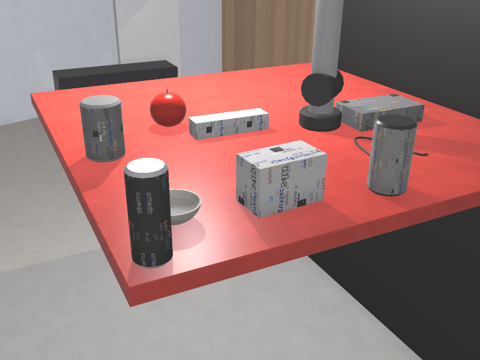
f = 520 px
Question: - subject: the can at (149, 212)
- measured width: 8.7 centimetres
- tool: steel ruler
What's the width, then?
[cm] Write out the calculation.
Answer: Real span = 8.7 cm (your figure)
So the width is 8.7 cm.
